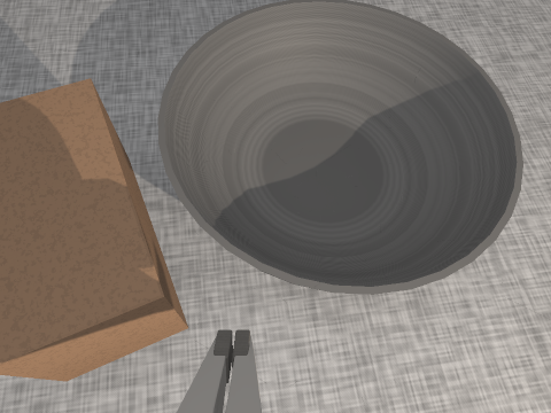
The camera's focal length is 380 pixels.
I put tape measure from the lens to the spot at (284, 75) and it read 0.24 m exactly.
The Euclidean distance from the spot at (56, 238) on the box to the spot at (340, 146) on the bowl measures 0.16 m.
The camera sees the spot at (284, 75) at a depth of 0.24 m.
